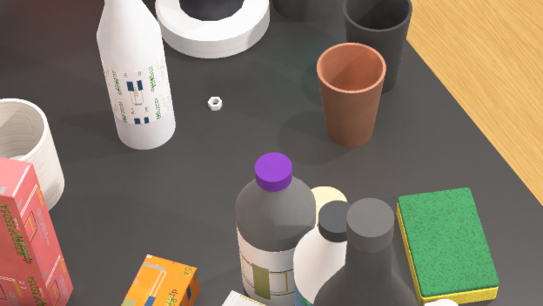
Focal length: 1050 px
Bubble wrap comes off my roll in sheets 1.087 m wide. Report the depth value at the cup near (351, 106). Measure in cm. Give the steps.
True span: about 10.8 cm
Endpoints: (351, 43), (351, 146)
Apparent span = 146 - 43 = 103 px
Depth = focal length * true span / apparent span = 1050 * 10.8 / 103 = 110.1 cm
